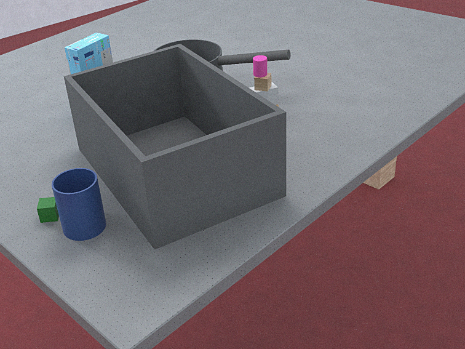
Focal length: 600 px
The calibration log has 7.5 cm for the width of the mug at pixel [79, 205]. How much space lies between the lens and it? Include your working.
True size: about 7.5 cm, as given
Edges: (57, 208), (101, 200)
Size in the image = sqrt((101 - 57)^2 + (208 - 200)^2) = 45 px
Depth = focal length * true size / size in the image = 600 * 7.5 / 45 = 100.0 cm
